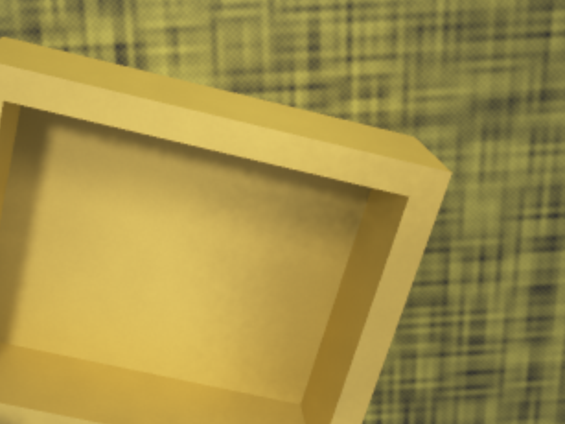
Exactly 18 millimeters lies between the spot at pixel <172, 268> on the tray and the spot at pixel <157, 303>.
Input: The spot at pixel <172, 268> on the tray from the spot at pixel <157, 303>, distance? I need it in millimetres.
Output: 18
